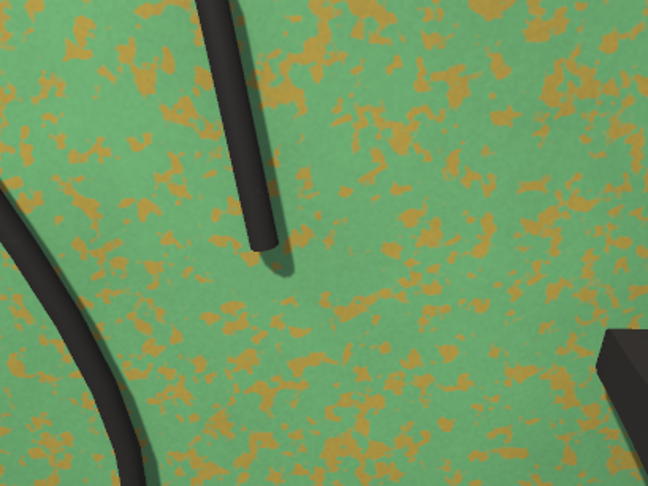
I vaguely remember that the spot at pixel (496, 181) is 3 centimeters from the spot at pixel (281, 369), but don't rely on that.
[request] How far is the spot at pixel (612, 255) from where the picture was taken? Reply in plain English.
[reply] Along the camera's viewing axis, the spot at pixel (612, 255) is 10 centimeters out.
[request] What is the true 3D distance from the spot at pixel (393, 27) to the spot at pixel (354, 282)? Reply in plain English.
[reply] Measured in 3D, the distance from the spot at pixel (393, 27) to the spot at pixel (354, 282) is 3 centimeters.
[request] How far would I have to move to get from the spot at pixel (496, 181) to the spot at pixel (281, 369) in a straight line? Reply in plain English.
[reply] Measured in 3D, the distance from the spot at pixel (496, 181) to the spot at pixel (281, 369) is 4 centimeters.
